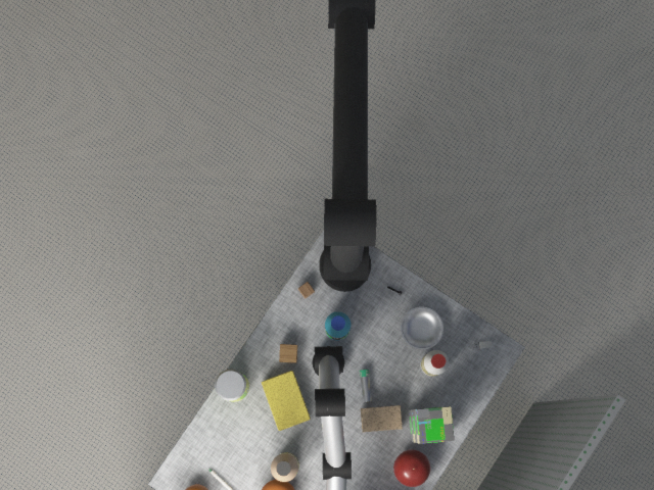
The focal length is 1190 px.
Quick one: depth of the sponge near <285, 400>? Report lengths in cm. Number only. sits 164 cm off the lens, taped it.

164

